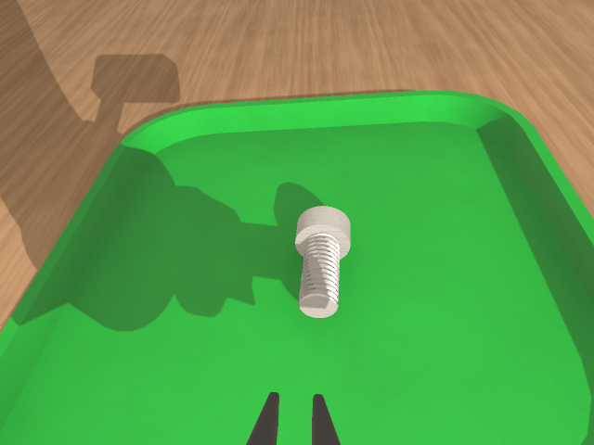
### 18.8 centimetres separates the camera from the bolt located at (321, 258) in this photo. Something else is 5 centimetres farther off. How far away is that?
That comes to 23.8 centimetres.

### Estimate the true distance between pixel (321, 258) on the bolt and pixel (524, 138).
Straight line: 13.8 centimetres.

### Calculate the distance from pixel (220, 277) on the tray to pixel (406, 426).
10.2 centimetres

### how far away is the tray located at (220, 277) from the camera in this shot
The depth is 21.1 centimetres.

